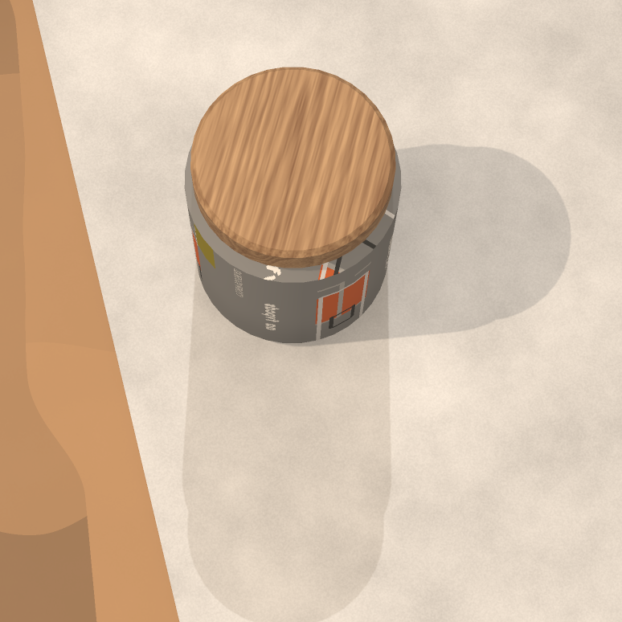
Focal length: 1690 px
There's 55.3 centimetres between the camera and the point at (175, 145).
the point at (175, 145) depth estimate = 55.3 centimetres
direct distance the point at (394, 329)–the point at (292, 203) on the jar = 9 centimetres
